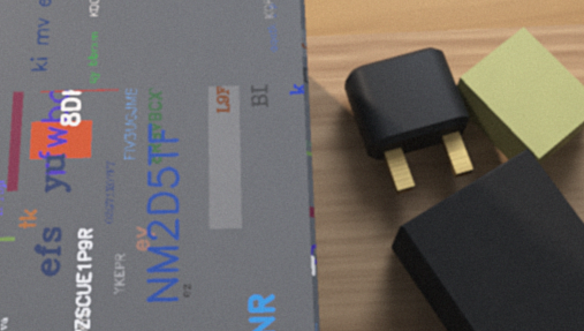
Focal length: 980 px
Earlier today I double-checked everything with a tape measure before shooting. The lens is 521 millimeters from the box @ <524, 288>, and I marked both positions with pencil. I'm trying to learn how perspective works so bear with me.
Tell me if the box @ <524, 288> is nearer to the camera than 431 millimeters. nope
